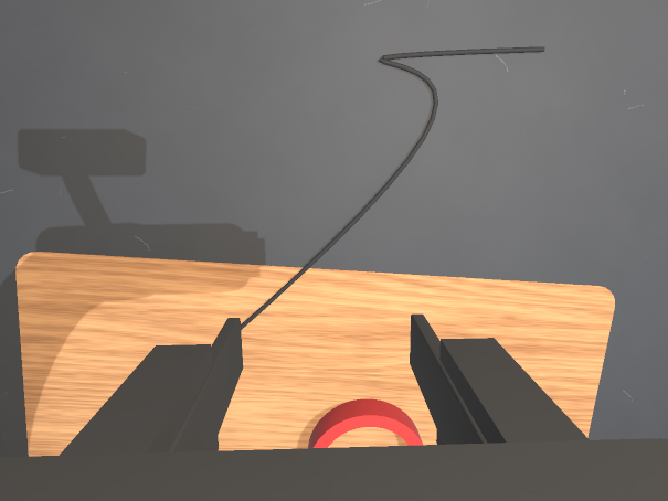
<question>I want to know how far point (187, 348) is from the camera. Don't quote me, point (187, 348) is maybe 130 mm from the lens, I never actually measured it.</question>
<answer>Close to 116 mm.</answer>
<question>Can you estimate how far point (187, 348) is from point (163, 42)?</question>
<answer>approx 264 mm</answer>
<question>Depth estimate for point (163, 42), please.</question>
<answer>303 mm or so.</answer>
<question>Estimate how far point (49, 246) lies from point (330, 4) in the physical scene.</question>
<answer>Looks like 268 mm.</answer>
